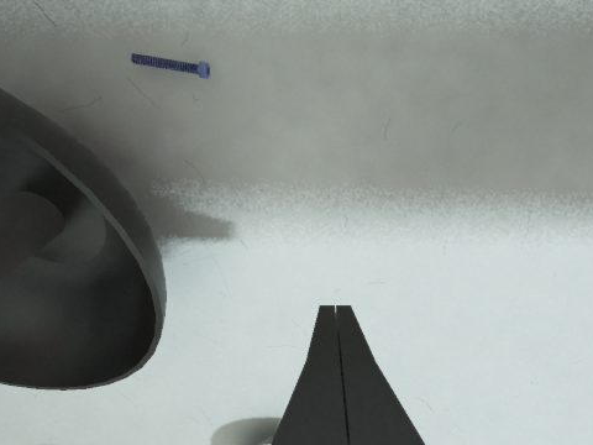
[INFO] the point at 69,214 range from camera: 7 in
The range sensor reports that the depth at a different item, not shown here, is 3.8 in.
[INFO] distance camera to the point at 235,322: 8.8 in
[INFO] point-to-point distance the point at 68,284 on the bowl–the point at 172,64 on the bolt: 6.4 in
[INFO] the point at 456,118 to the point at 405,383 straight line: 8.4 in
